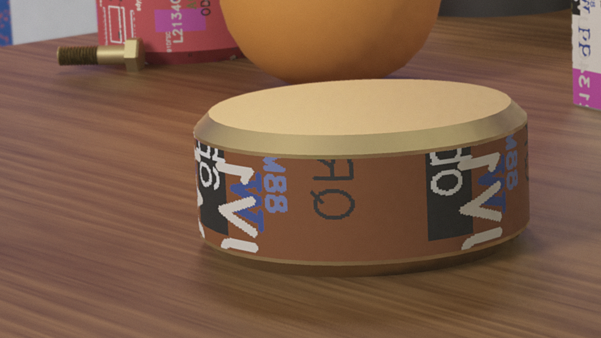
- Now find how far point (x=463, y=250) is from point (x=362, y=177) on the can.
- about 0.032 metres
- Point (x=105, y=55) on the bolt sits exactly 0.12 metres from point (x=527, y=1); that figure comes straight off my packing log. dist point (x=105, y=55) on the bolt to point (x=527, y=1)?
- 0.12 metres
